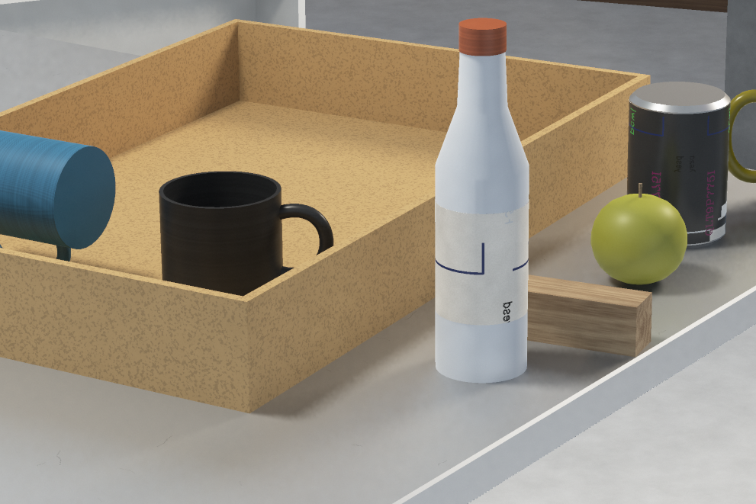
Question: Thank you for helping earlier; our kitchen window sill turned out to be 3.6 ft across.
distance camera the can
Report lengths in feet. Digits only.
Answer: 6.2

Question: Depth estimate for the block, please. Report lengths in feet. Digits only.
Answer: 5.6

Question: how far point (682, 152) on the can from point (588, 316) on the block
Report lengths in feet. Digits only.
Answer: 0.7

